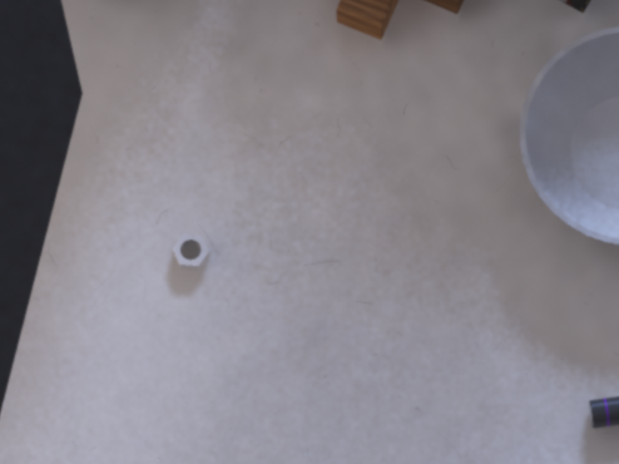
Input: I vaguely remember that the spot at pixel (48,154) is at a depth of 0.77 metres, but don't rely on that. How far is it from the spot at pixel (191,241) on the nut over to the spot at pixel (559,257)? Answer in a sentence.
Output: Taking depth into account, the spot at pixel (191,241) on the nut and the spot at pixel (559,257) are 0.19 metres apart.
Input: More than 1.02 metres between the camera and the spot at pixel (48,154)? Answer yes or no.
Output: Yes
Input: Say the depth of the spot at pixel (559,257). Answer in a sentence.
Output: The spot at pixel (559,257) sits 2.07 metres from the camera.
